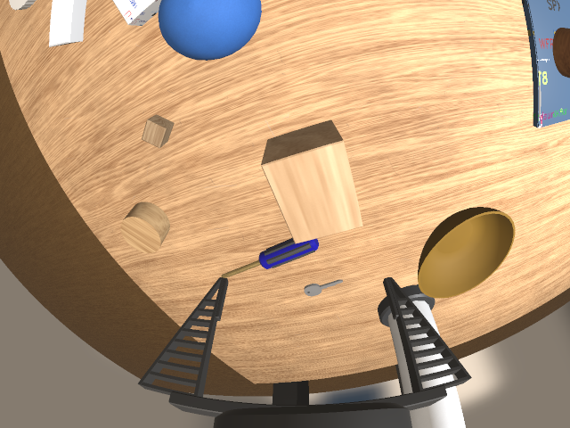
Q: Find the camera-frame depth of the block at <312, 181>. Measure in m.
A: 0.169 m
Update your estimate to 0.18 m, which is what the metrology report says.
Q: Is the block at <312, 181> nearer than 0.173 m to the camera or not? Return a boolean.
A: false
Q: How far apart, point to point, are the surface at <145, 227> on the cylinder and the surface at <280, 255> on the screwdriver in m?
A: 0.152 m
